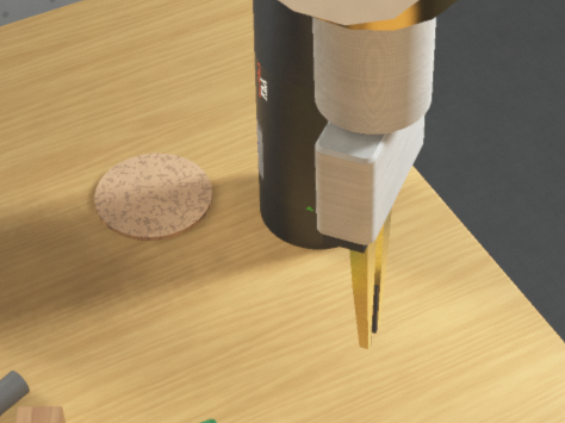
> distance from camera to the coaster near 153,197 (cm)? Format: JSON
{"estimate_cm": 100.1}
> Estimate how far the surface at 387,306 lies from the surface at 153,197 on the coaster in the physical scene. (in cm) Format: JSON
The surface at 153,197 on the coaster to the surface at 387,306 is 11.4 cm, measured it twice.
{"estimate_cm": 11.4}
